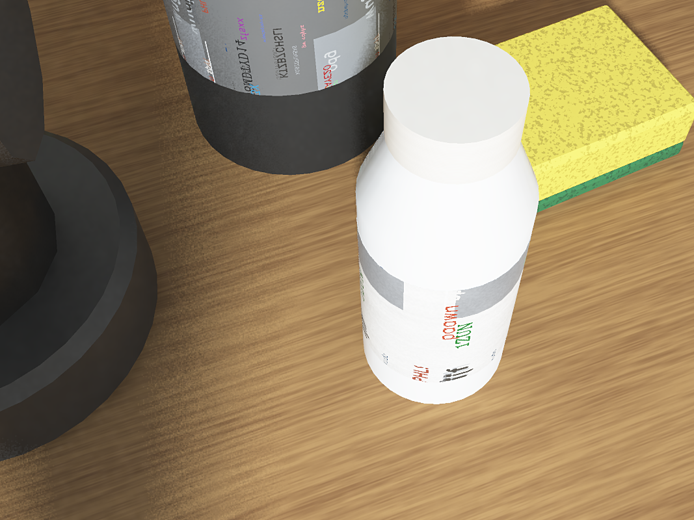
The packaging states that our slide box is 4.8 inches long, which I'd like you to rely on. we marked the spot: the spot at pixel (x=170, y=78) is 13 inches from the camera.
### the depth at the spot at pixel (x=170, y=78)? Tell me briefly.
That's given as 13 inches.

